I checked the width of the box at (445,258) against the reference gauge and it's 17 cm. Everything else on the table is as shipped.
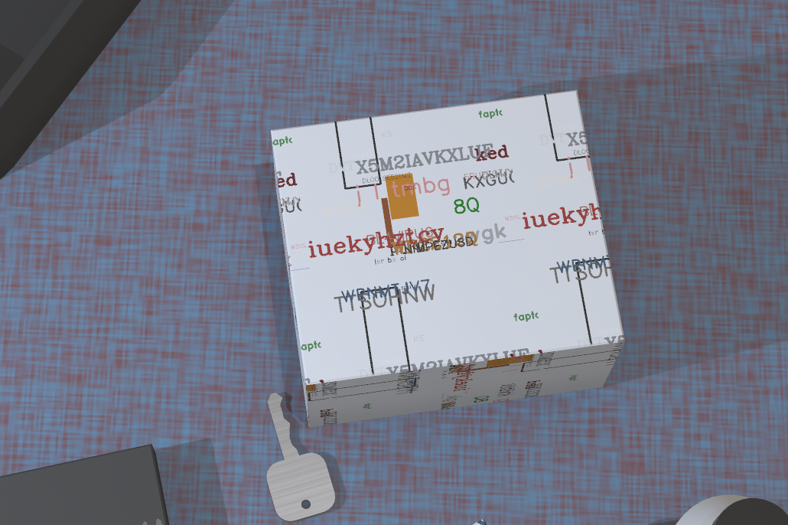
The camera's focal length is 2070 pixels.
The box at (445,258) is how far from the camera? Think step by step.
Actual span ≈ 17.0 cm (from the question)
Edge pixels: (289, 279), (604, 235)
Apparent span = √((604 − 289)² + (279 − 235)²) = 318 px
Distance = focal length × actual span ÷ apparent span = 2070 × 17.0 ÷ 318 = 110.7 cm
